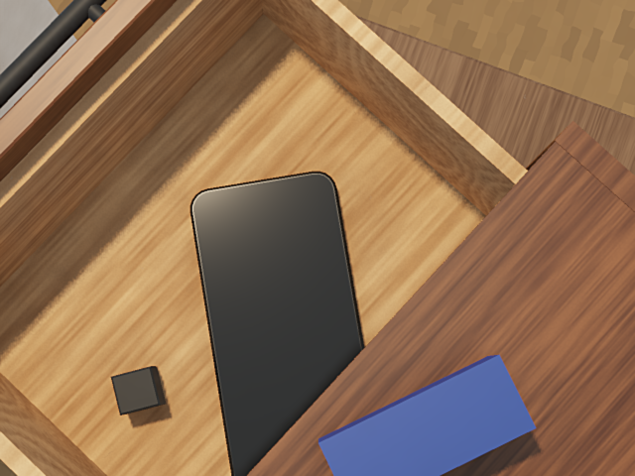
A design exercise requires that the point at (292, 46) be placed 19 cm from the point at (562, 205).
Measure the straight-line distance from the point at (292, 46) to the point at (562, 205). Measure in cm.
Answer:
20.1 cm
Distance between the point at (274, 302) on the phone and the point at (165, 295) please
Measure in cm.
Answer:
5.7 cm
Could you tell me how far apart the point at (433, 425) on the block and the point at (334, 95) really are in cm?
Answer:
23.2 cm
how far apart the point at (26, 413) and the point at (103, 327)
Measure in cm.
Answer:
6 cm
